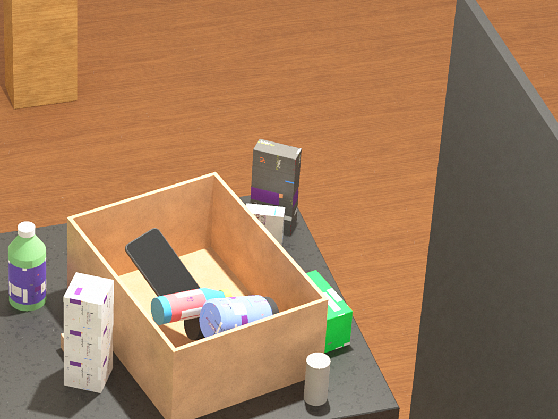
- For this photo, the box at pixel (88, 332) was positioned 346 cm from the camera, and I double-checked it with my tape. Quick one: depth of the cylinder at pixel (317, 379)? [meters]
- Depth: 3.5m.
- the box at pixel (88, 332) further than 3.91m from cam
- no
